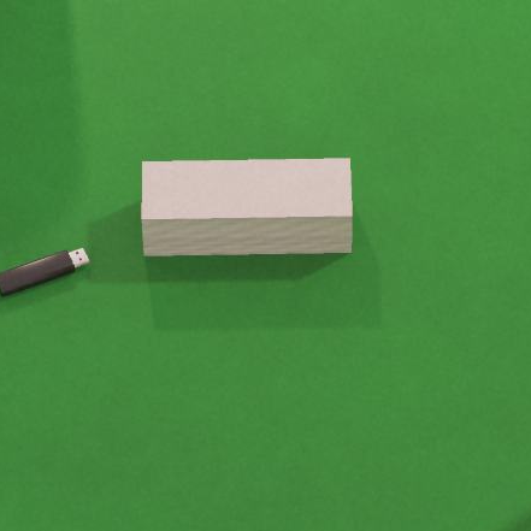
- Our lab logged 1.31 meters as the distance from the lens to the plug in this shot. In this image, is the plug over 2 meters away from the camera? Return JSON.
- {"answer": false}
